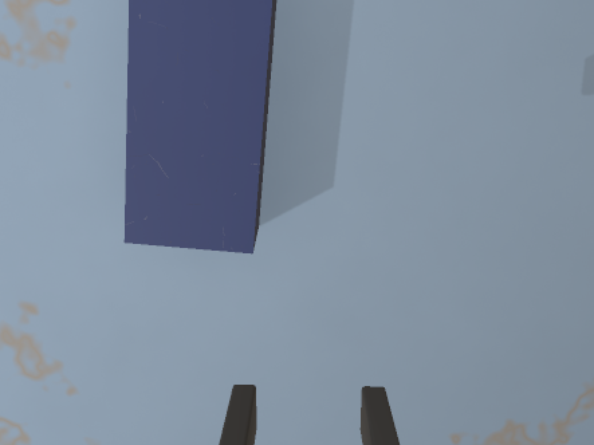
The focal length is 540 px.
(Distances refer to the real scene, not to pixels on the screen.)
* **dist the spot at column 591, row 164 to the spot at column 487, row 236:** 6 cm
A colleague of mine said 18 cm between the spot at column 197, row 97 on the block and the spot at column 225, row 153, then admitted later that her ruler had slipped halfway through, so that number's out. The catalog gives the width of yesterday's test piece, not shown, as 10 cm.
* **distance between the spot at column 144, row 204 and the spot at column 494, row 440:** 22.8 cm
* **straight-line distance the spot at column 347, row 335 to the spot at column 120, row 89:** 16.8 cm
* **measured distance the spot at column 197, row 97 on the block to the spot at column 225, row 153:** 2.4 cm
